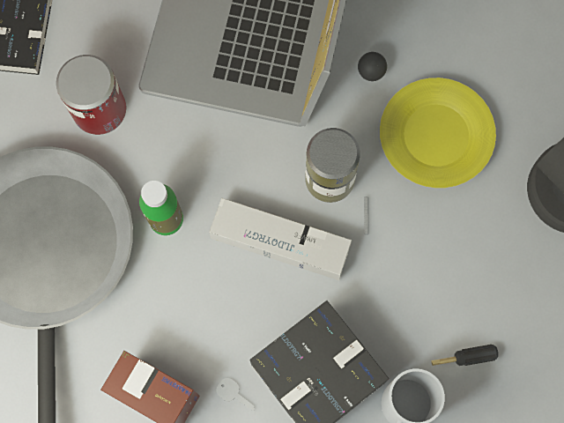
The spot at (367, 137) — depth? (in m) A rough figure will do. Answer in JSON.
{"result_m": 1.4}

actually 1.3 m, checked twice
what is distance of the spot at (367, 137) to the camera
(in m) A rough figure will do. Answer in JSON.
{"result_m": 1.3}

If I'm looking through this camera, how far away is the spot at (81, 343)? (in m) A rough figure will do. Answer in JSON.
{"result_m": 1.2}

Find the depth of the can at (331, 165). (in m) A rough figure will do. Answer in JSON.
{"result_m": 1.2}

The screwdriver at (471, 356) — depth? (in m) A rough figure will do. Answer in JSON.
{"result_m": 1.2}

